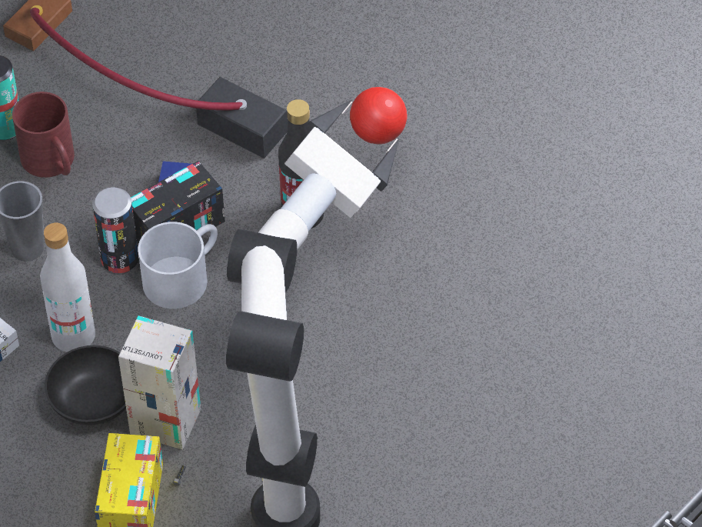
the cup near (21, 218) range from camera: 3.4 metres
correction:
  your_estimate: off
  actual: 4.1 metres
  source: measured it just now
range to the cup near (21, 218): 4.1 metres
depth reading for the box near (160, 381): 3.8 metres
